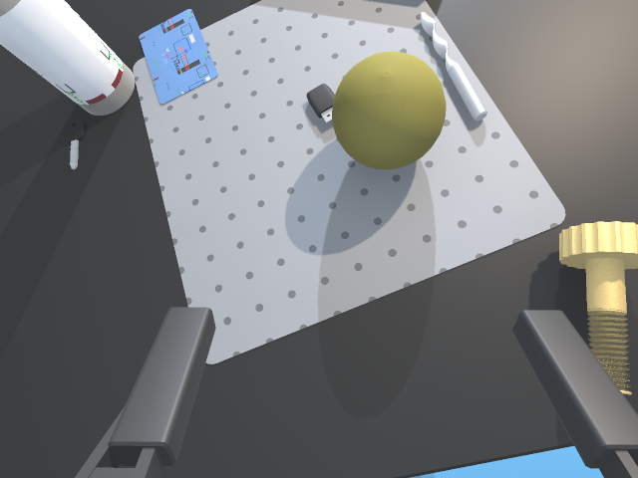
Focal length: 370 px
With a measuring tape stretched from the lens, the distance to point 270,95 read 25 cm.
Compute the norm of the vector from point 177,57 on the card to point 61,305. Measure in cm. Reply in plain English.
It comes to 19.1 cm.
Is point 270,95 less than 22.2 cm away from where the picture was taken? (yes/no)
No.
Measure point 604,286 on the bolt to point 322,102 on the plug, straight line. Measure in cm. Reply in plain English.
17.5 cm
